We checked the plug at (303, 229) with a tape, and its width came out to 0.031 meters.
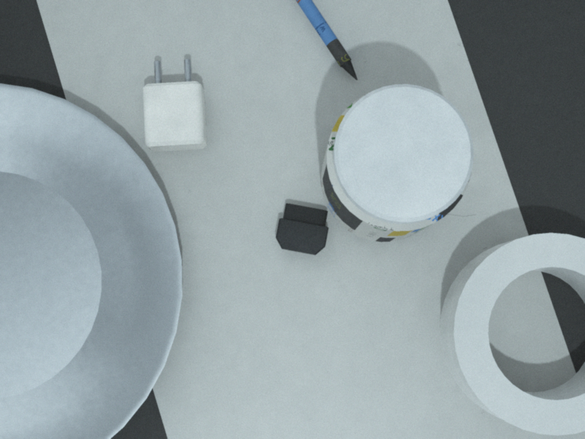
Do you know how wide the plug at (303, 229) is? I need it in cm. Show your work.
True span ≈ 3.1 cm, as given
There's nothing to calculate: the width is 3.1 cm.
